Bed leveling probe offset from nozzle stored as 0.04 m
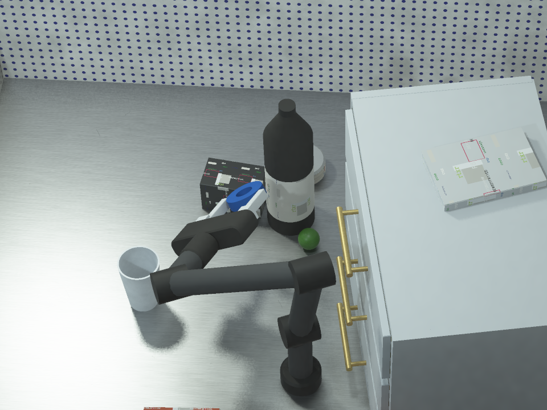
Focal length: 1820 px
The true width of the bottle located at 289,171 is 0.09 m.
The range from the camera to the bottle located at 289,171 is 3.19 m.
